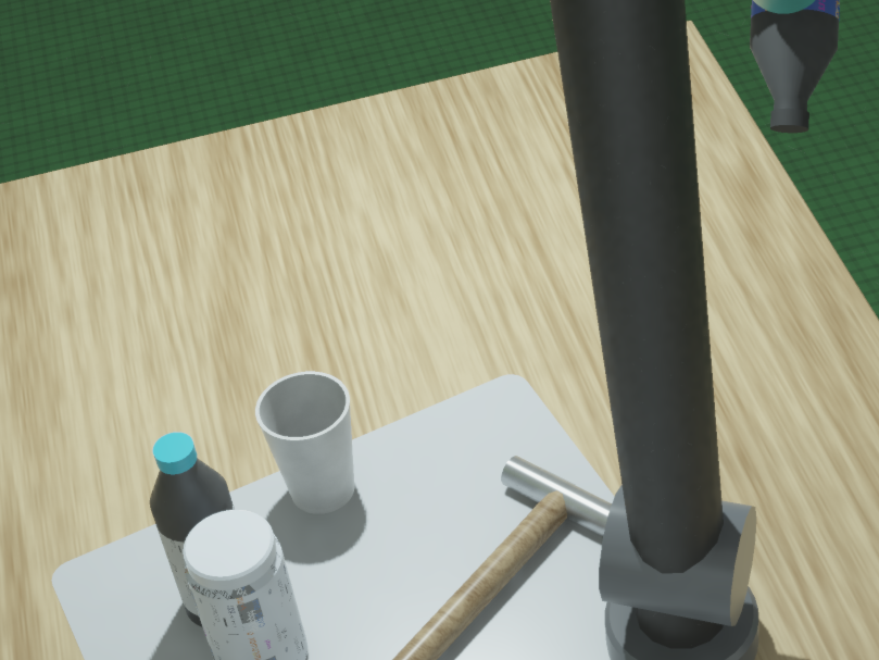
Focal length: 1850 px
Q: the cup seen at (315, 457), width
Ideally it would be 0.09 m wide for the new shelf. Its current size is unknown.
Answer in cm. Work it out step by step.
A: Depth: about 147.5 cm
Opposite edges: (268, 445), (350, 440)
Size in pixels = sqrt((350 - 268)^2 + (445 - 440)^2) = 82 px
Physical size = depth * size in pixels / focal length = 147.5 * 82 / 1850 = 6.5 cm
